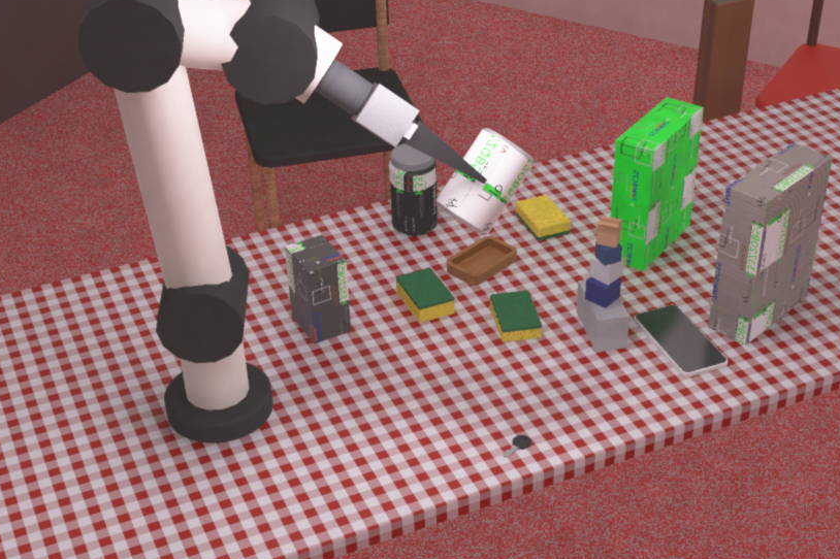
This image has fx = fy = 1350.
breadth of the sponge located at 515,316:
0.06 m
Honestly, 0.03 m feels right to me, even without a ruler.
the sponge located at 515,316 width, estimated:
0.06 m
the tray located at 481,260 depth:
2.07 m
